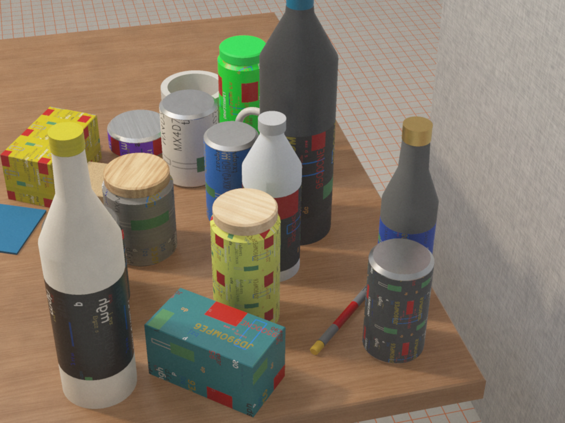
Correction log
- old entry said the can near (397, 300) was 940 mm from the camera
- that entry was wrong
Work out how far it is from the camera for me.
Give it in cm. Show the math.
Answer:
Physical size ≈ 6.5 cm
Edges: (365, 297), (428, 305)
Apparent size = √((428 - 365)² + (305 - 297)²) = 64 px
Focal length ≈ 1010 px
Depth = focal length · physical size / apparent size = 1010 · 6.5 / 64 = 102.6 cm
